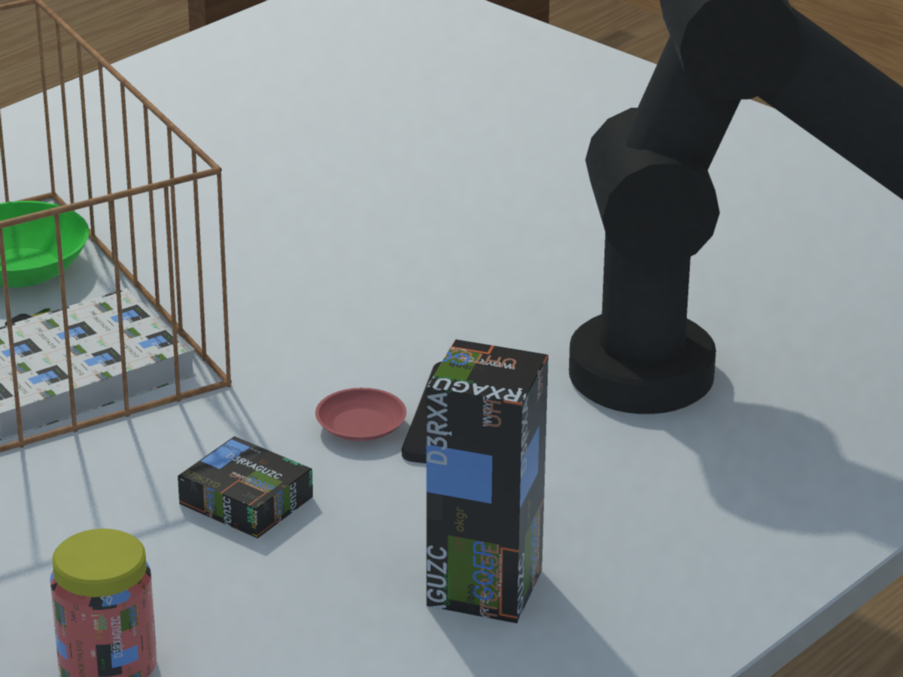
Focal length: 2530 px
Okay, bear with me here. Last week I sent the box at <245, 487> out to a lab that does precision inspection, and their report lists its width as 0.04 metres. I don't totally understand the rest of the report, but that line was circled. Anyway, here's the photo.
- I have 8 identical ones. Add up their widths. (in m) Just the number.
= 0.32
